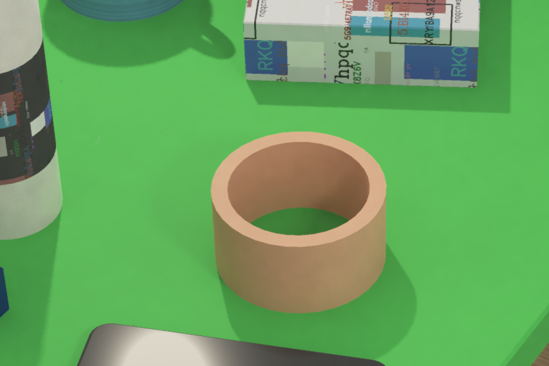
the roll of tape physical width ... 92 millimetres
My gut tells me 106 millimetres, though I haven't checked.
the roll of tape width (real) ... 92 millimetres
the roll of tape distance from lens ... 1133 millimetres
